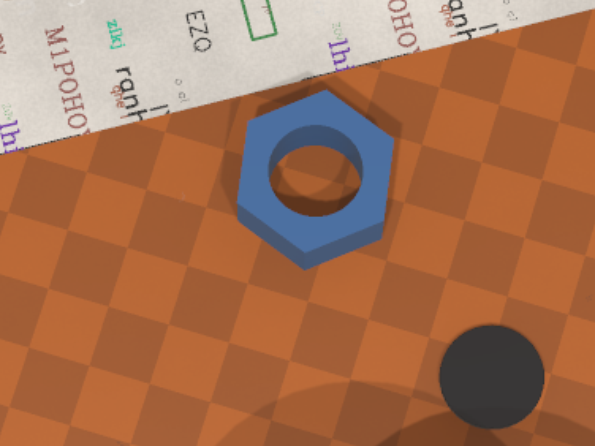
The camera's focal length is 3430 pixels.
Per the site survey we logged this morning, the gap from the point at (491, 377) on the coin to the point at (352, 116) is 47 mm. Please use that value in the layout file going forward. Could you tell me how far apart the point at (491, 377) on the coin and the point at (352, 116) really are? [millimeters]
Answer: 47 mm
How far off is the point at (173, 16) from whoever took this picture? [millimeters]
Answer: approximately 561 mm
